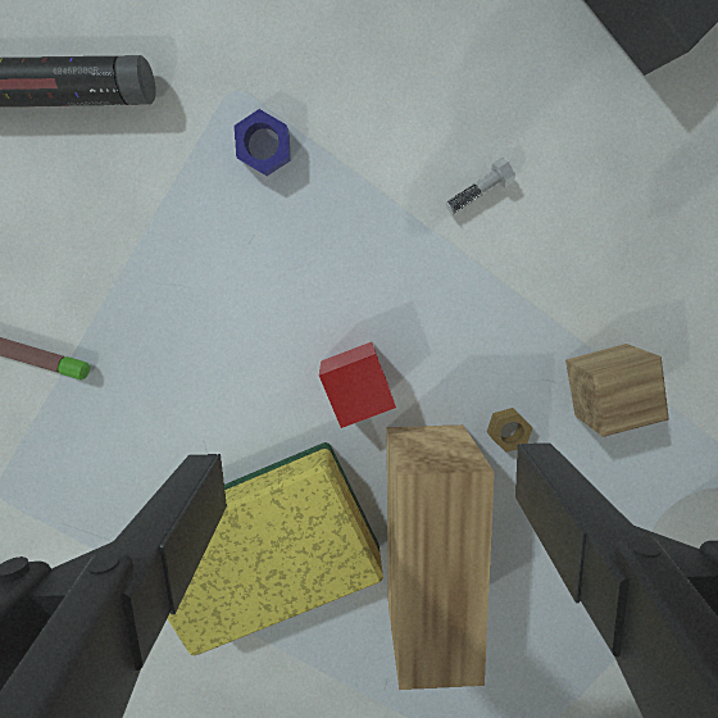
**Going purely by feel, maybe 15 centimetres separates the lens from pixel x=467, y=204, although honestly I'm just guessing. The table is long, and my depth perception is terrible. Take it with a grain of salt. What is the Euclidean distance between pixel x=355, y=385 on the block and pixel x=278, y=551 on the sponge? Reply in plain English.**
Looks like 8 centimetres.

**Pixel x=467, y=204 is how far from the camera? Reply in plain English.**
The depth is 20 centimetres.

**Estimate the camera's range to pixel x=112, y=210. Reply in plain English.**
Approximately 20 centimetres.

